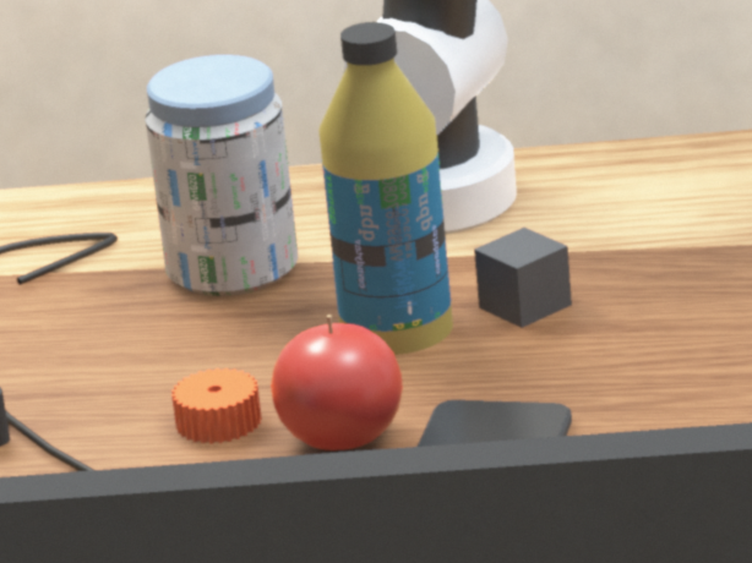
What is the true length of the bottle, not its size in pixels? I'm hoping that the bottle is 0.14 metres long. 0.19 metres.
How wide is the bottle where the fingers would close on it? 0.06 metres.
